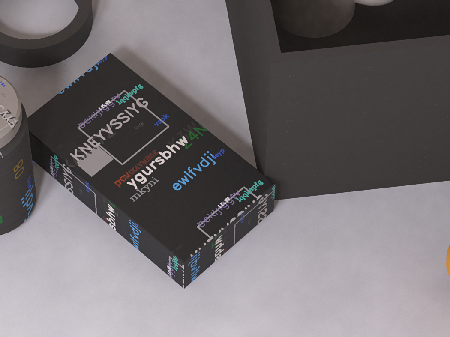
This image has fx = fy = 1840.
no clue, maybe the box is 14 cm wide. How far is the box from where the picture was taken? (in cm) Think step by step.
Physical span ≈ 10.1 cm
Opposite edges: (102, 219), (190, 116)
Apparent span = √((190 − 102)² + (219 − 116)²) = 135 px
Depth = focal length × physical span / apparent span = 1840 × 10.1 / 135 = 137.7 cm
